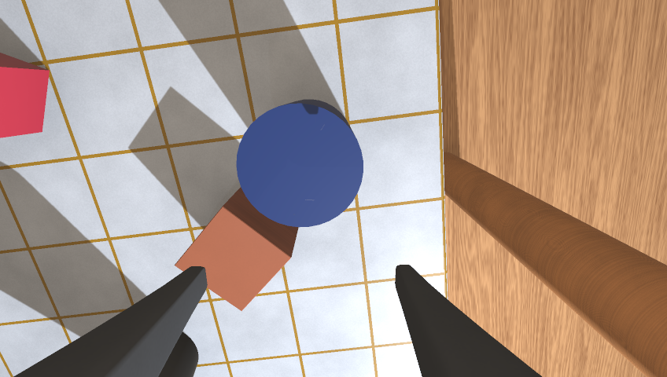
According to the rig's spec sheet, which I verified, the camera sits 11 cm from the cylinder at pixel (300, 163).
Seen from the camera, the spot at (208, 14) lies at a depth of 14 cm.
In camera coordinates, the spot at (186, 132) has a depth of 16 cm.
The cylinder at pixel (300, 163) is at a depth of 11 cm.
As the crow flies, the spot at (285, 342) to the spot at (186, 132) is 13 cm.
